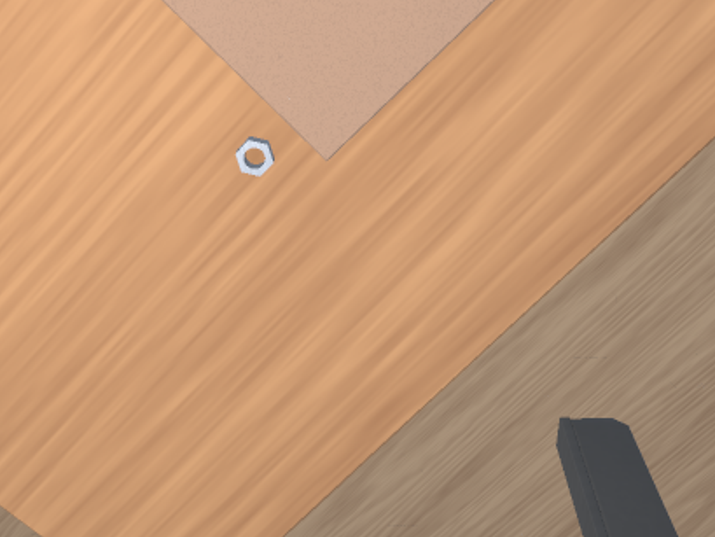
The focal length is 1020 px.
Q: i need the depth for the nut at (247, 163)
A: 48.4 cm
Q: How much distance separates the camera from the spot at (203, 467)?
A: 54.9 cm
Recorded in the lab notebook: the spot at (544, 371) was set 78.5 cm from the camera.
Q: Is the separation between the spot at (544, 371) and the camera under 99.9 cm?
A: Yes
